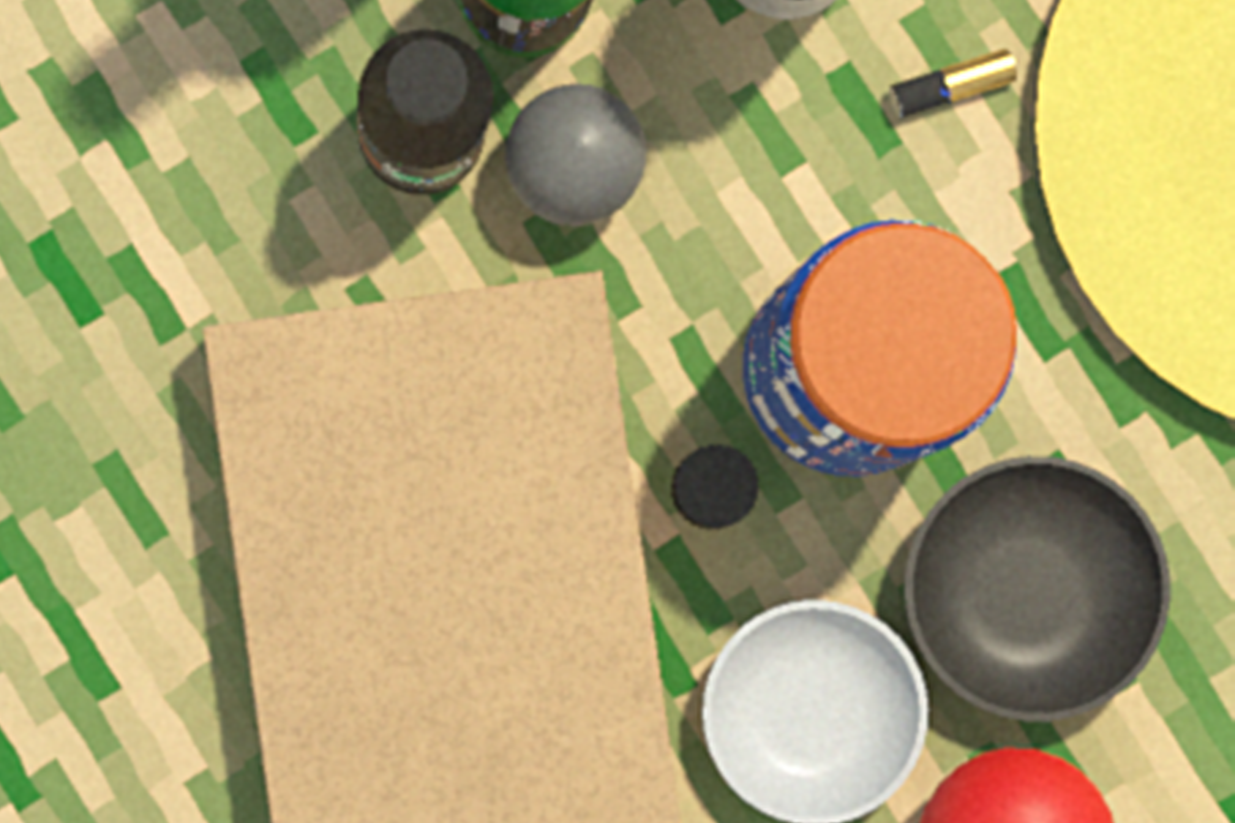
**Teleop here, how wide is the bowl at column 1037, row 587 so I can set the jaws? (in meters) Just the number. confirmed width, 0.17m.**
0.17

